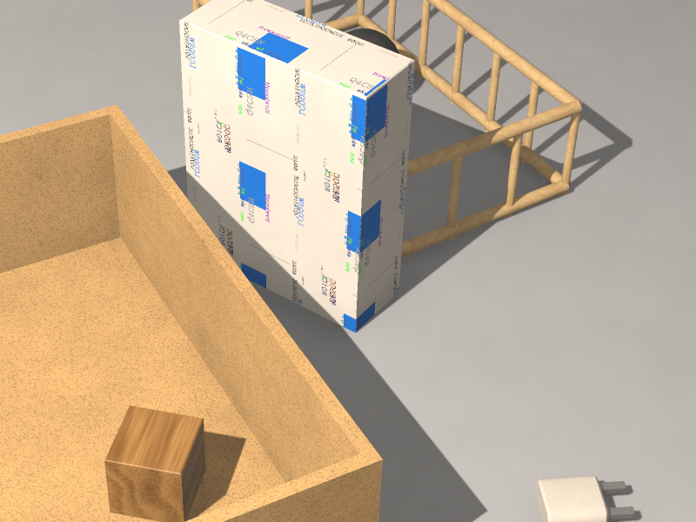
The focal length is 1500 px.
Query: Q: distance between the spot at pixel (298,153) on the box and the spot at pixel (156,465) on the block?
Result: Straight line: 9.6 inches.
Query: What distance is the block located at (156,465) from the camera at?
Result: 36.7 inches from the camera.
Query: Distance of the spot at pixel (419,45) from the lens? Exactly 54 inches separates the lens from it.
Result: The answer is 54 inches.
